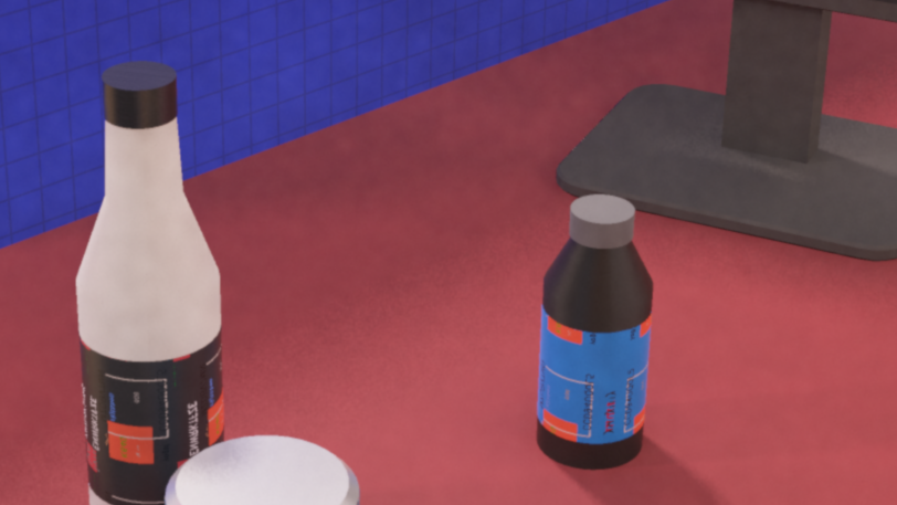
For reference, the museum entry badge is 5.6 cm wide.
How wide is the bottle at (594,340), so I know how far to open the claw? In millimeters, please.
51 millimetres
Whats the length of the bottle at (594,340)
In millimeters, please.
134 millimetres
